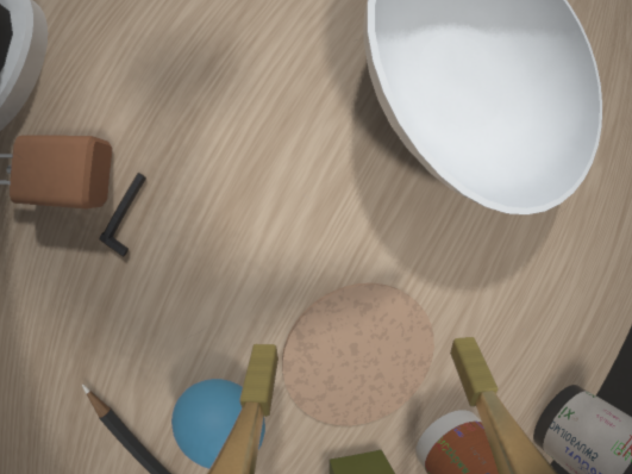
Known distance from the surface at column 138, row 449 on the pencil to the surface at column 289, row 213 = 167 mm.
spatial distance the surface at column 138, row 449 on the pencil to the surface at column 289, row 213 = 167 mm
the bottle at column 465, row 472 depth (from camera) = 160 mm
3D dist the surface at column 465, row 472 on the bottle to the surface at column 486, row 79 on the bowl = 237 mm
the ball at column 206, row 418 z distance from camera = 135 mm
